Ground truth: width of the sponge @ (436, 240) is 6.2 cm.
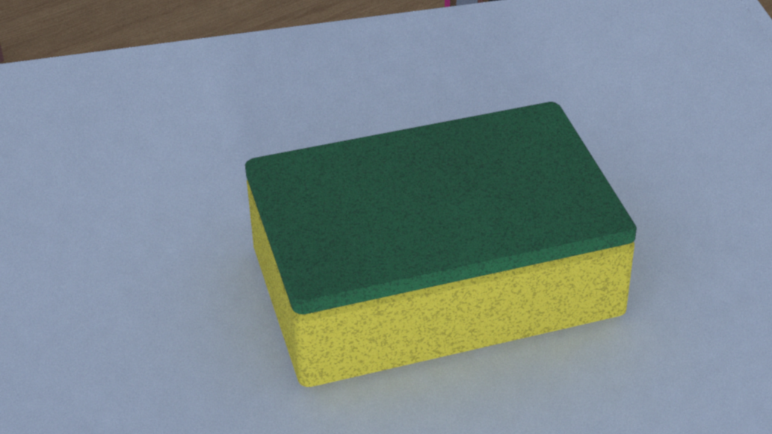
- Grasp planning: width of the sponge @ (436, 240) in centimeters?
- 6.2 cm
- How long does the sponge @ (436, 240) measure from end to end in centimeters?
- 9.2 cm
